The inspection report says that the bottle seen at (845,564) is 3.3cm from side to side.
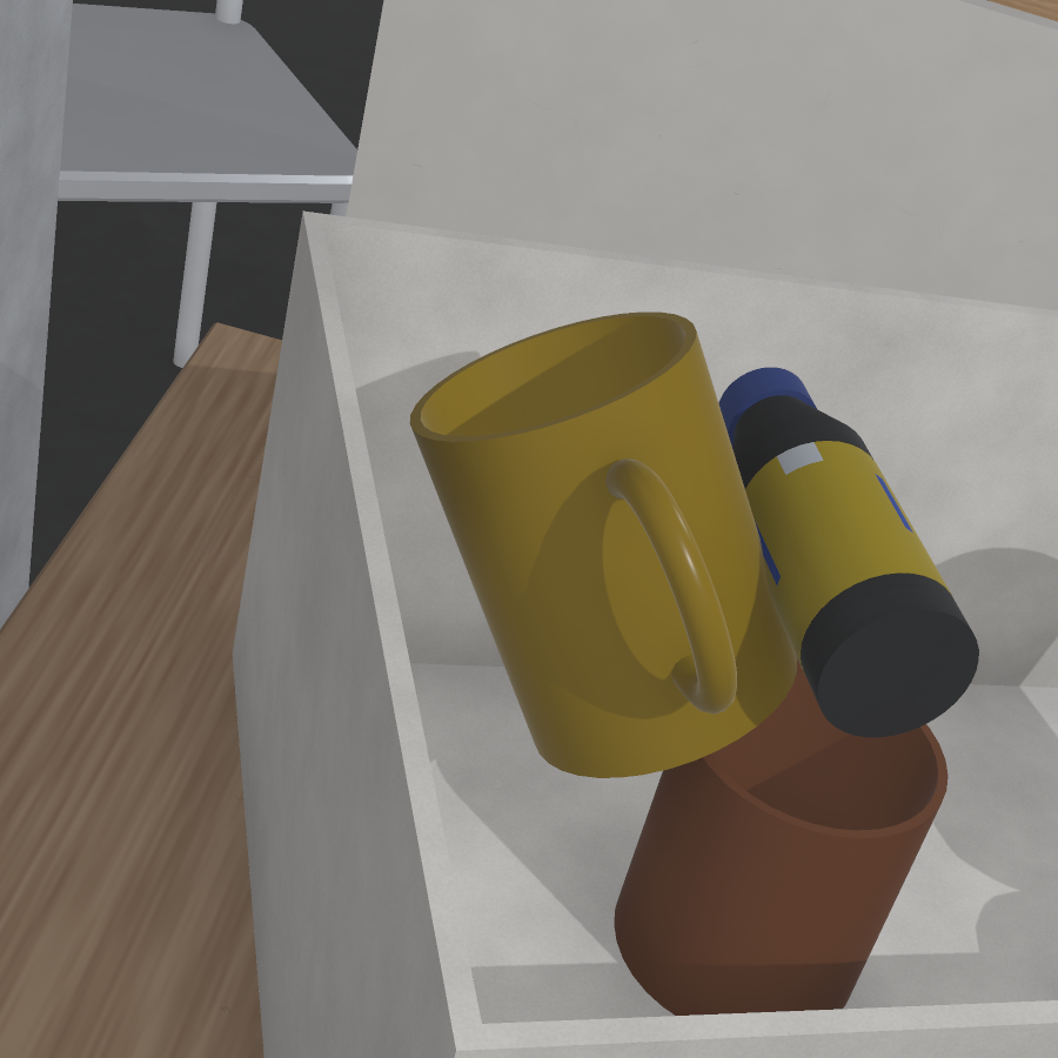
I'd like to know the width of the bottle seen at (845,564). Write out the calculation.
True size = 3.3 cm (from the question)
So the width is 3.3 cm.
